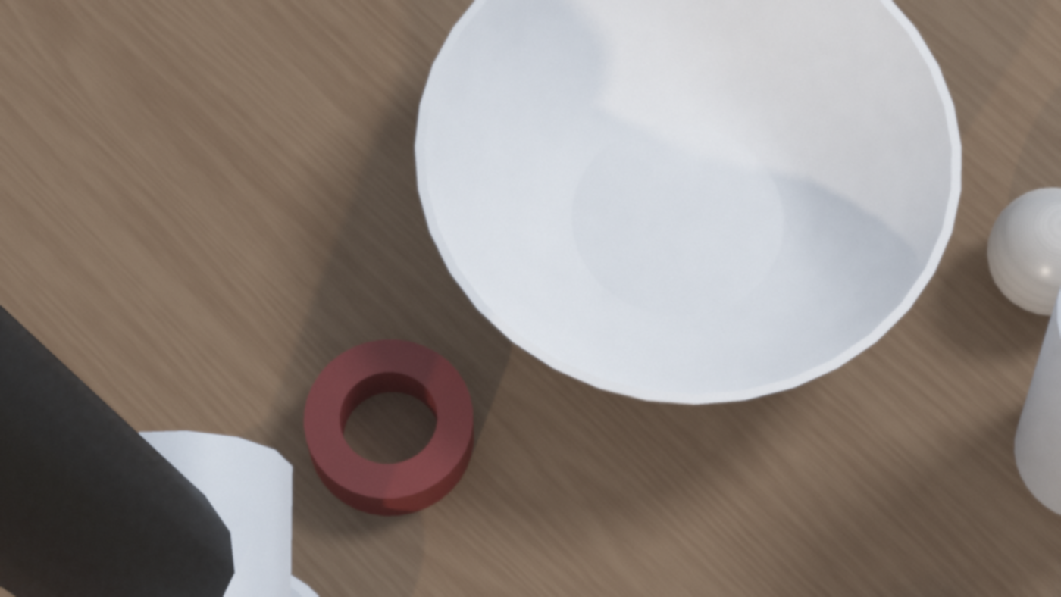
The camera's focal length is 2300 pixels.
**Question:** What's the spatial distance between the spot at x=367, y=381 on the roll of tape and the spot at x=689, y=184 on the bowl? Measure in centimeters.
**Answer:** ~13 cm.

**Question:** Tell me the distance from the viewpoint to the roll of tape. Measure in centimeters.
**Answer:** ~76 cm.

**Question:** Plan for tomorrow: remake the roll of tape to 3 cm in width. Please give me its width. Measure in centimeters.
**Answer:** ~5 cm.

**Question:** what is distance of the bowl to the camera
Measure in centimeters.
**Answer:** ~80 cm.

